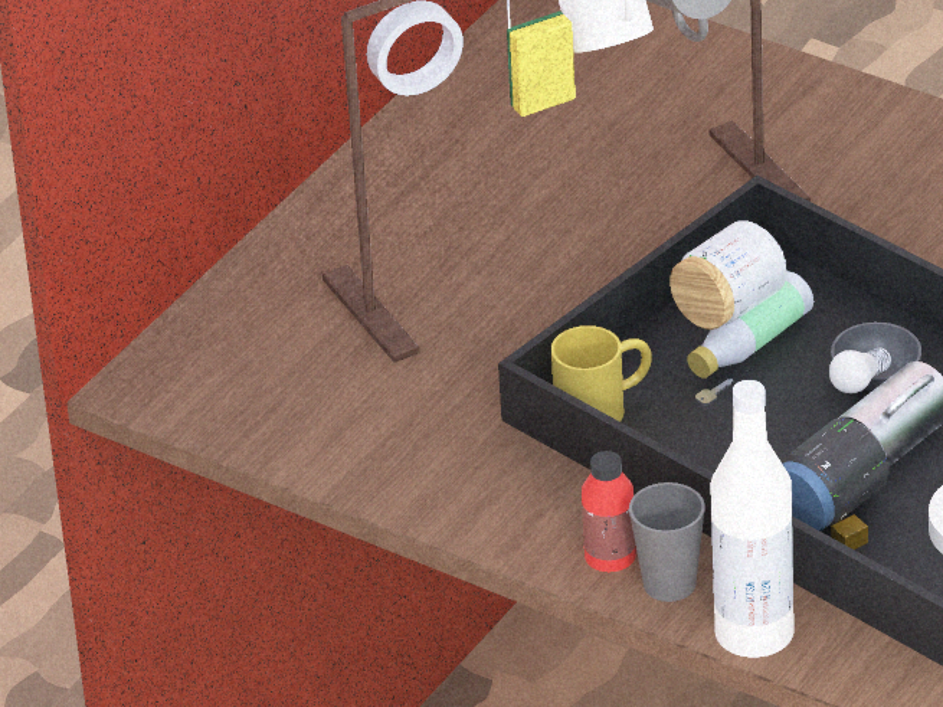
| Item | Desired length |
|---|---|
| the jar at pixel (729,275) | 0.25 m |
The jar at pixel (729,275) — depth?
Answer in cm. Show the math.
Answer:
Real span: about 11.7 cm
Edge pixels: (680, 307), (776, 243)
Apparent span = sqrt((776 - 680)^2 + (307 - 243)^2) = 115 px
Focal length: about 5240 px
Depth = focal length * real span / apparent span = 5240 * 11.7 / 115 = 533.1 cm
